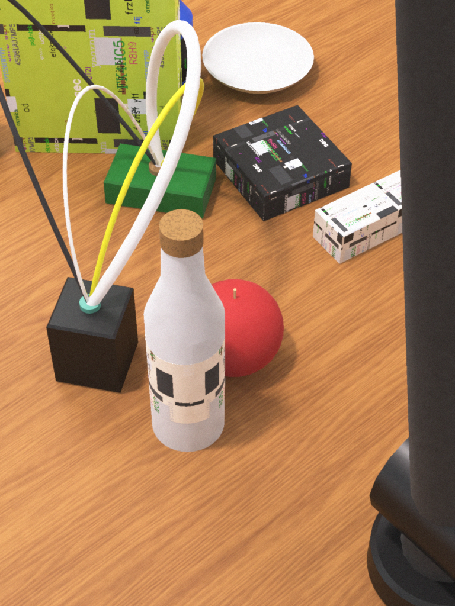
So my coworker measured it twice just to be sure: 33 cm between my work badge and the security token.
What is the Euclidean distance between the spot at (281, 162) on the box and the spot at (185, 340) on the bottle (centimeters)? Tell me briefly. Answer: Approximately 33.9 cm.
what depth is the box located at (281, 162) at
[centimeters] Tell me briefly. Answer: Looks like 111.3 cm.
